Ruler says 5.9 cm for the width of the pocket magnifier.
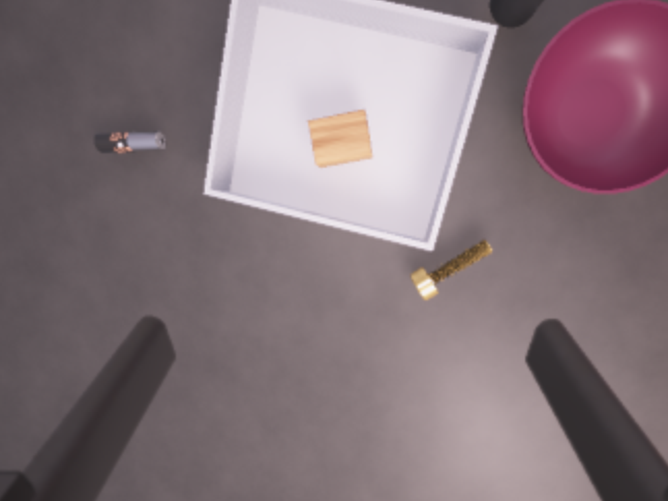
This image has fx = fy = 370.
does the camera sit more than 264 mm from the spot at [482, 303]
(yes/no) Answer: yes
